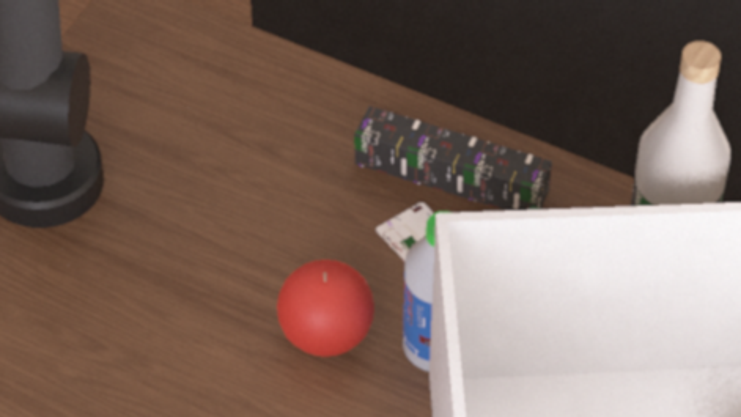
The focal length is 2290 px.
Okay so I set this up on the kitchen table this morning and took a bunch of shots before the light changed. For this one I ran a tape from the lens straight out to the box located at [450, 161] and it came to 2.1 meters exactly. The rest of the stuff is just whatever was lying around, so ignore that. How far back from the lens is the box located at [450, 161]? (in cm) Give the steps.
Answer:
Distance = 210.0 cm (given)
So the depth is 210.0 cm.
